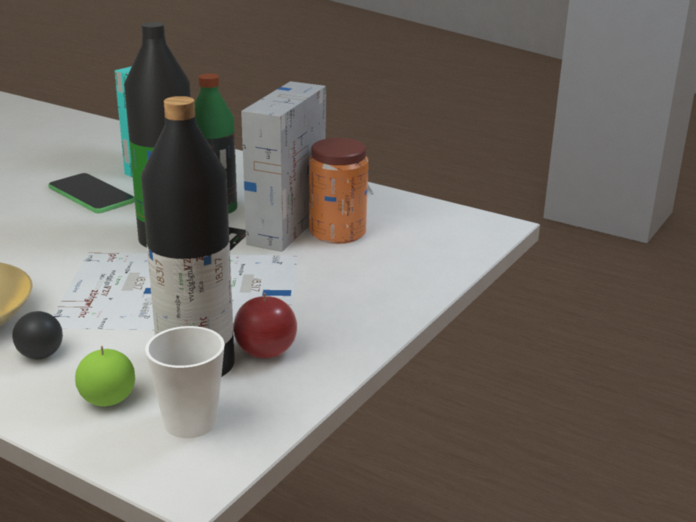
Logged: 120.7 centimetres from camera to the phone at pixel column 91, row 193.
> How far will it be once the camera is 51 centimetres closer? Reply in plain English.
That comes to 69.7 centimetres.
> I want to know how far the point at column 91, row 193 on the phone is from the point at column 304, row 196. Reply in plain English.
It comes to 29.4 centimetres.
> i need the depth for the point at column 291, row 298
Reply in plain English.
98 centimetres.
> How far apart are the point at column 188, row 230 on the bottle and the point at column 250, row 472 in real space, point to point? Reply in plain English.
Straight line: 20.1 centimetres.
